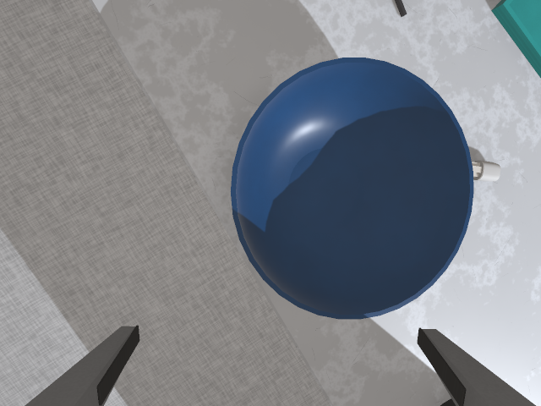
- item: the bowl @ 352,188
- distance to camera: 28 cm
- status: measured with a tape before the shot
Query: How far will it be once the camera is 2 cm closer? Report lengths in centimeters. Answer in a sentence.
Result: It works out to 26 cm.
